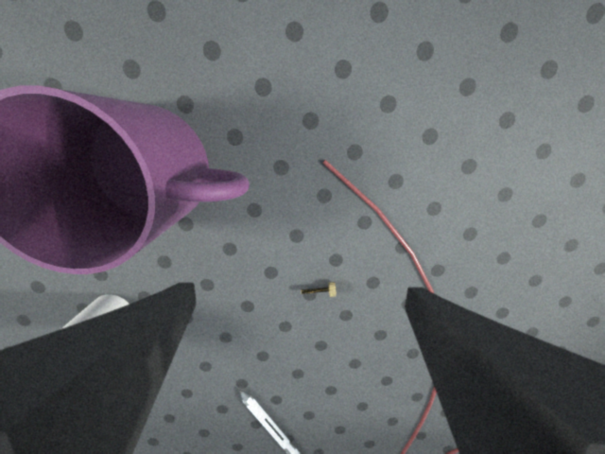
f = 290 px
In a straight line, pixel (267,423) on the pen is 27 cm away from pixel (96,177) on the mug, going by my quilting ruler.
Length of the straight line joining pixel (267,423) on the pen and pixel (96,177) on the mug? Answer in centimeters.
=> 27 cm
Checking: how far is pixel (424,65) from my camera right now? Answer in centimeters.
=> 19.6 cm
